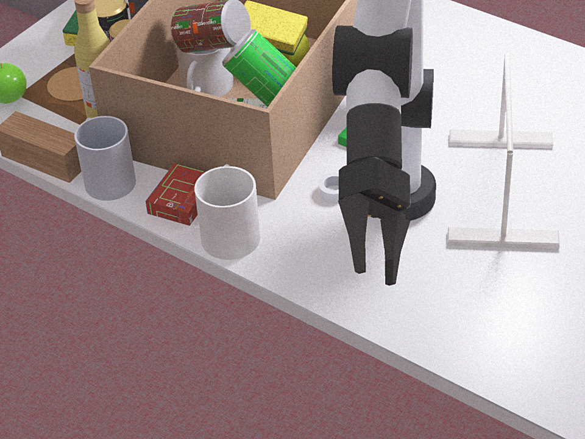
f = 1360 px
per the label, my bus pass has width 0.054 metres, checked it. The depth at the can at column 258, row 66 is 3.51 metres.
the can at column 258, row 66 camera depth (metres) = 3.51
